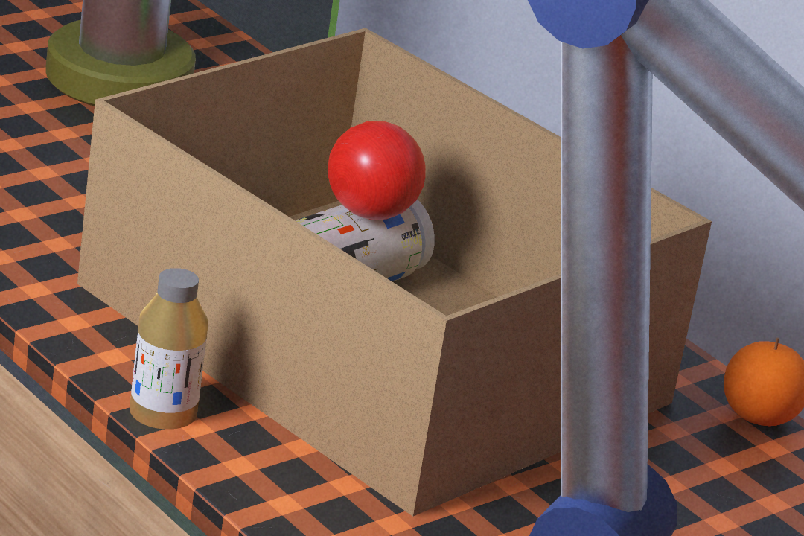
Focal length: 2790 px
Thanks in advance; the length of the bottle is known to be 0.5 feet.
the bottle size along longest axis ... 0.5 feet
